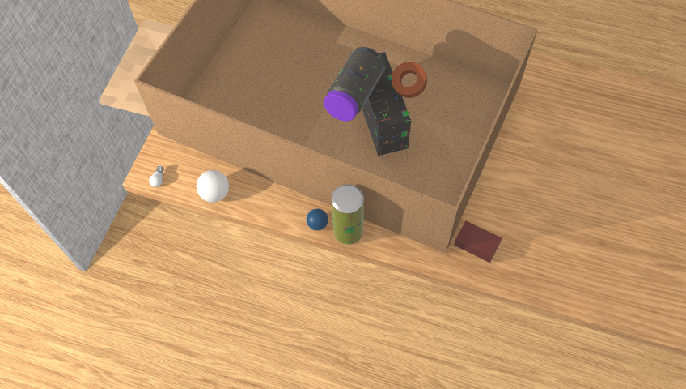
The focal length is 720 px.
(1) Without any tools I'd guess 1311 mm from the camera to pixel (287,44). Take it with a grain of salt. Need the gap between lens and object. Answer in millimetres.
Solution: About 1502 mm
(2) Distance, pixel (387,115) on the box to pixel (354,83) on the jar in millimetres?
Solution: About 96 mm
